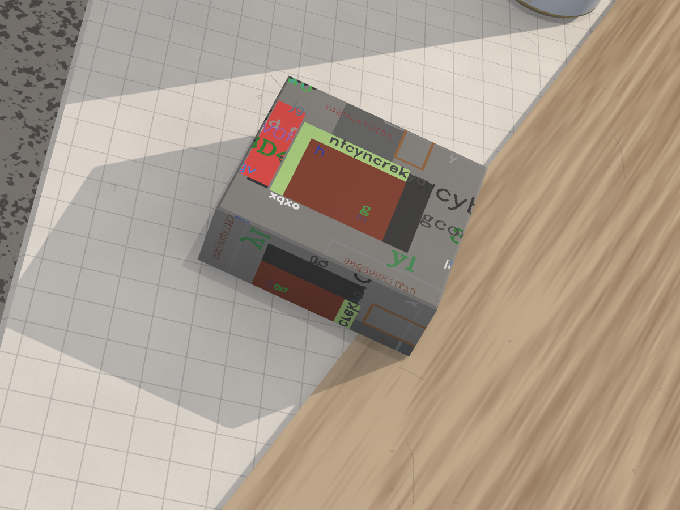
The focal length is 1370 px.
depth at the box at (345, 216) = 45 cm
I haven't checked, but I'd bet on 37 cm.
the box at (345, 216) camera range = 45 cm
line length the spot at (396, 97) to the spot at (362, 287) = 12 cm
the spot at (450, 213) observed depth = 47 cm
